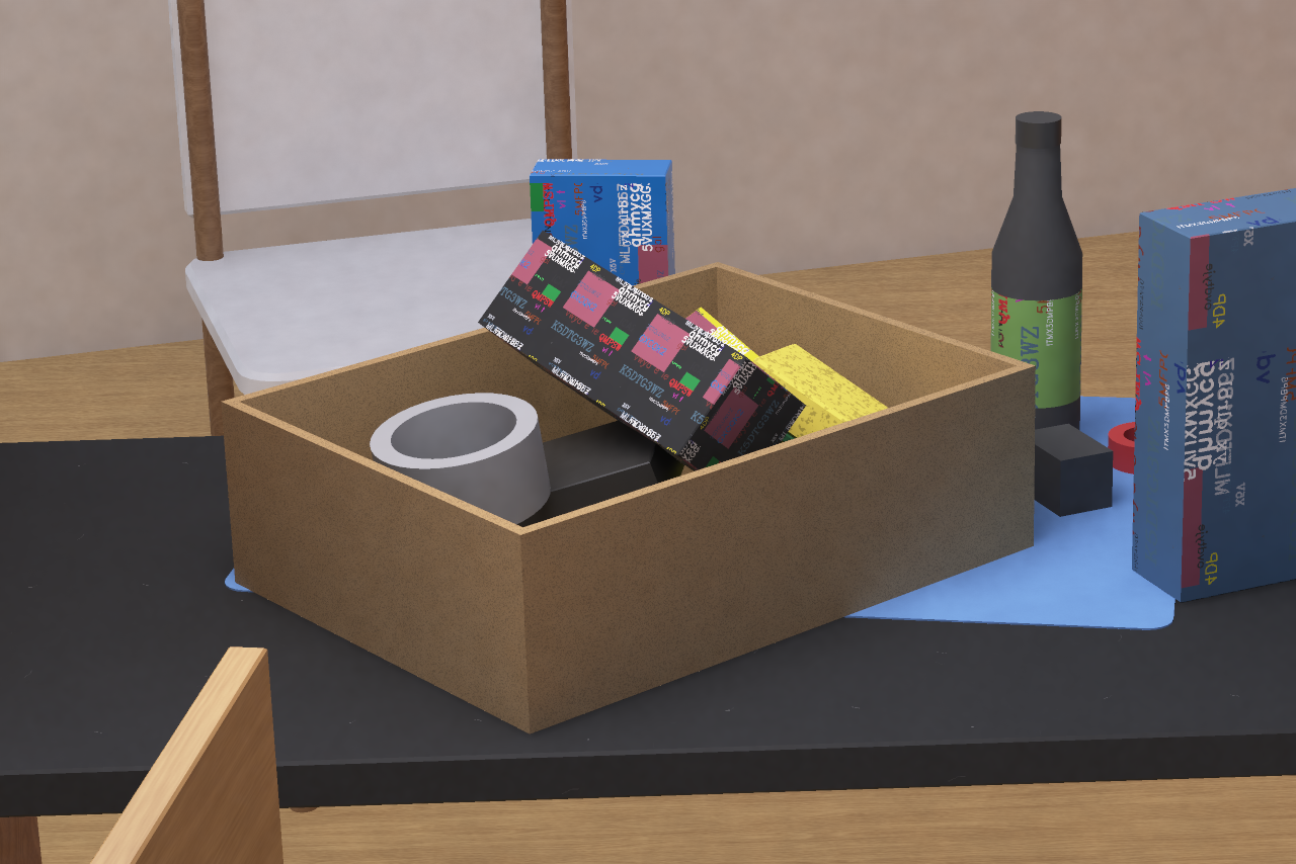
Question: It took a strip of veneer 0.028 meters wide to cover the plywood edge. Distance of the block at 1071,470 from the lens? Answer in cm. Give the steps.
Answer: Physical span ≈ 4.9 cm
Endpoints: (1035, 470), (1112, 470)
Span in the image = 1112 - 1035 = 77 px
Focal length ≈ 3390 px
Distance from the camera = focal length × physical span / span in the image = 3390 × 4.9 / 77 = 215.7 cm
